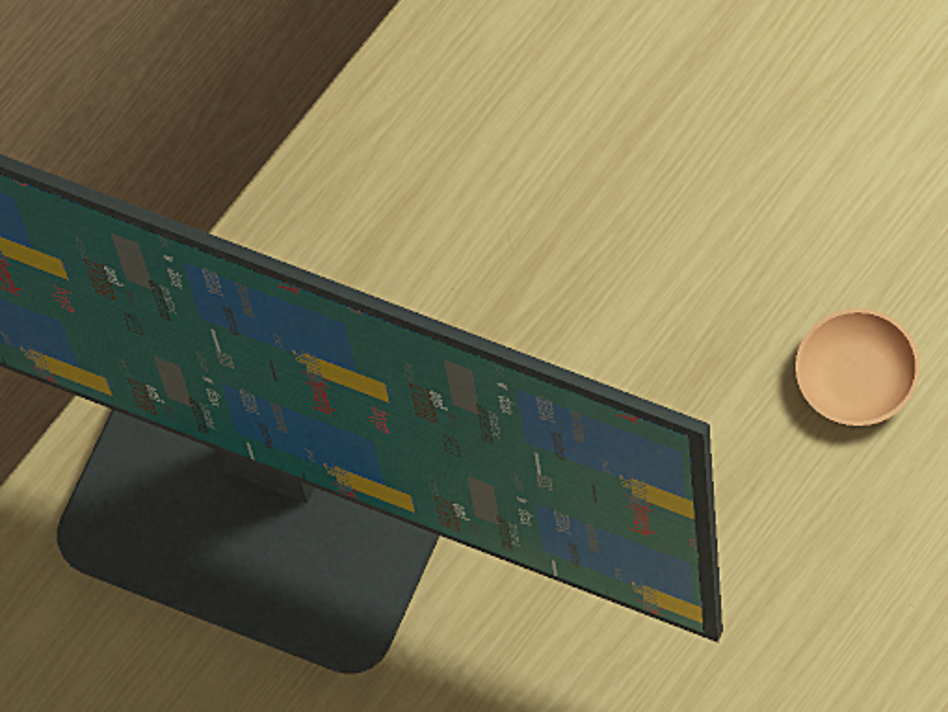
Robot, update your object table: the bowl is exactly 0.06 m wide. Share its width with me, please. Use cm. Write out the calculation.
Physical size = 6.0 cm (your figure)
So the width is 6.0 cm.
